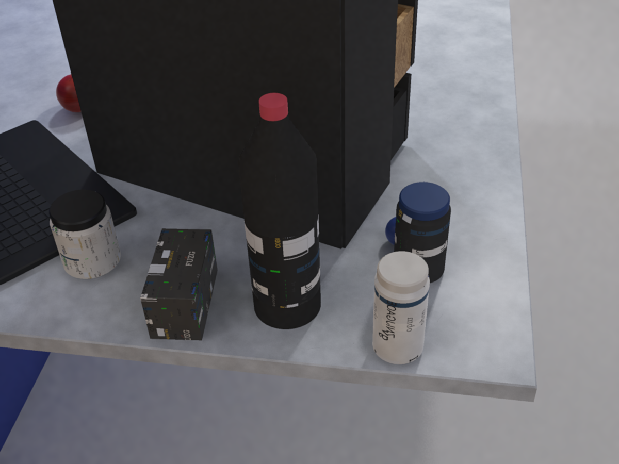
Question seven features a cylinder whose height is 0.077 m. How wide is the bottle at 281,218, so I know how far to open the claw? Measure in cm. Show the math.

Distance ≈ 92.1 cm
Endpoints: (243, 212), (317, 209)
Size in pixels = √((317 - 243)² + (212 - 209)²) = 74 px
Focal length ≈ 810 px
Actual size = distance · size in pixels / focal length = 92.1 · 74 / 810 = 8.4 cm
